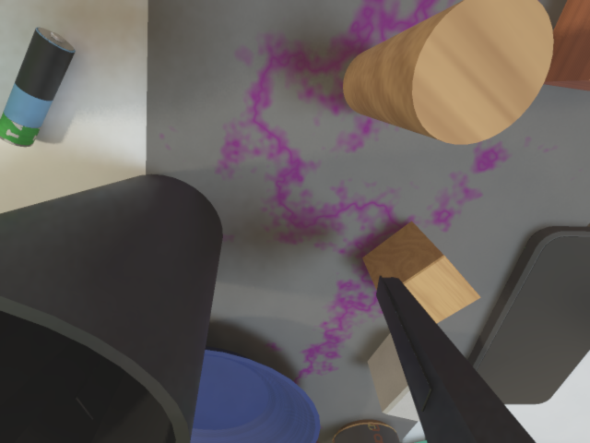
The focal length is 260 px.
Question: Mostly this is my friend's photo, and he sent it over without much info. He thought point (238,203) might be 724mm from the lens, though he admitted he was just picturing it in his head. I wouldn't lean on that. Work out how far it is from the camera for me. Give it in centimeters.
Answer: I'd estimate 12 cm.

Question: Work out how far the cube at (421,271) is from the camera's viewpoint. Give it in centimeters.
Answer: I'd estimate 10.2 cm.

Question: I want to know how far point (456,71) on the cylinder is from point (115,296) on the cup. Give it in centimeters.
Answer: About 7.2 cm.

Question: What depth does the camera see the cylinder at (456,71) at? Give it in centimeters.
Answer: Depth: 4.3 cm.

